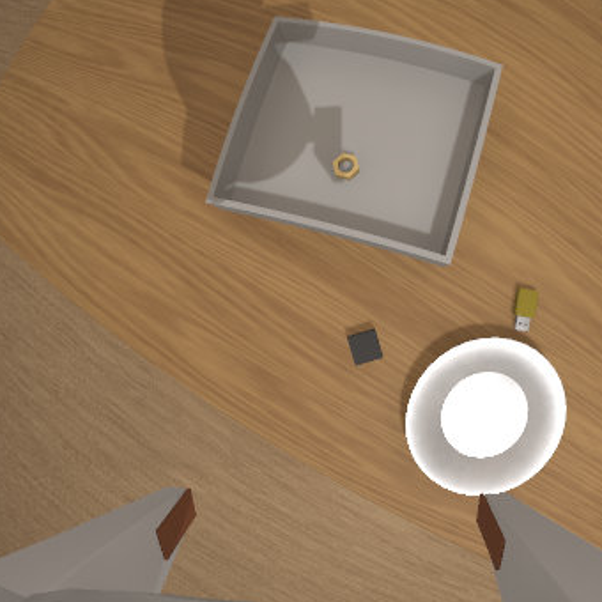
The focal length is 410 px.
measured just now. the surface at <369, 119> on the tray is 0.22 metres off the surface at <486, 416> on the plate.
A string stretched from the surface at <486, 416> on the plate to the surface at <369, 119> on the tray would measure 0.22 metres.
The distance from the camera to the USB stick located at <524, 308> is 0.24 metres.
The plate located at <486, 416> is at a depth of 0.25 metres.
